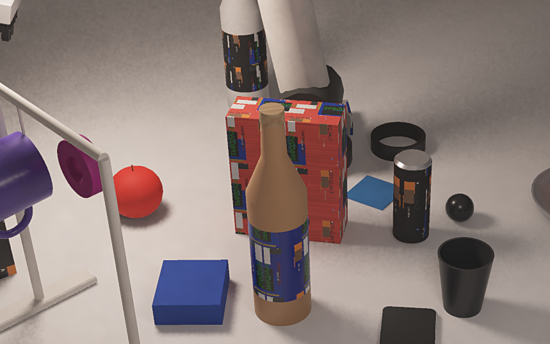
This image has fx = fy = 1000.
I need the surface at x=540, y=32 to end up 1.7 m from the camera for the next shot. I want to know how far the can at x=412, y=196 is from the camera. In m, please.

1.39 m.

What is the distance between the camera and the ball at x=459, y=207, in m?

1.46 m.

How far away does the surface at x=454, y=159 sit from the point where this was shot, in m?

1.63 m.

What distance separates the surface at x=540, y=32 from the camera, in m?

2.04 m.

